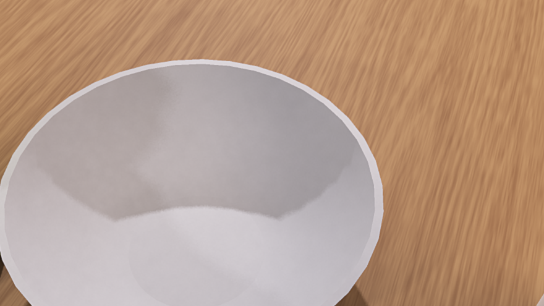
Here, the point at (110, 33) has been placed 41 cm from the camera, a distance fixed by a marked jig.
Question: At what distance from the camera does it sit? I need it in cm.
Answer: 41 cm

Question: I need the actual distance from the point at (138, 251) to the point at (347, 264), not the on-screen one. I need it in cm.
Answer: roughly 9.6 cm

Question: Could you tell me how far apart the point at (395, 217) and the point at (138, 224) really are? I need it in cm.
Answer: roughly 12 cm

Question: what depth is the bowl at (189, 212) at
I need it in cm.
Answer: roughly 31.5 cm

